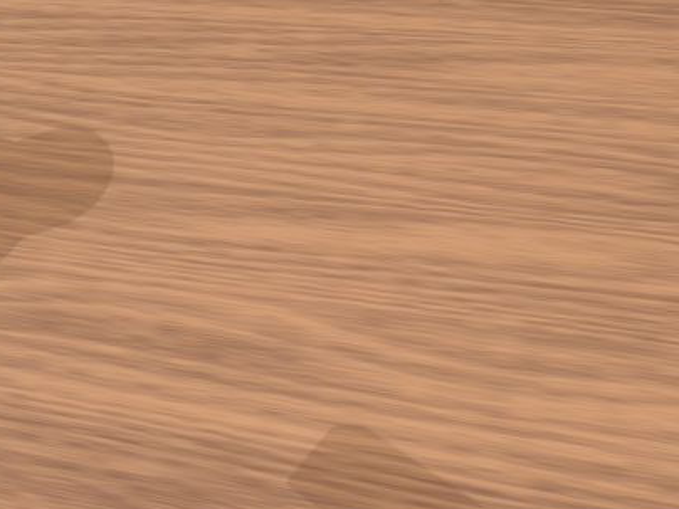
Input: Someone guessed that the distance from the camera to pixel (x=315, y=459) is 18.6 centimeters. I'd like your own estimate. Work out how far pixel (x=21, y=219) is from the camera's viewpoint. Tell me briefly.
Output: Somewhere near 20.1 centimeters.
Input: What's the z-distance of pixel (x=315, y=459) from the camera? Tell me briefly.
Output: 15.7 centimeters from the camera.
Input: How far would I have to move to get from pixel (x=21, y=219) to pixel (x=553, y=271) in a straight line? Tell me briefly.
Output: About 13.2 centimeters.
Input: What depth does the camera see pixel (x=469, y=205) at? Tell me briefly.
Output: It's 18.1 centimeters away.
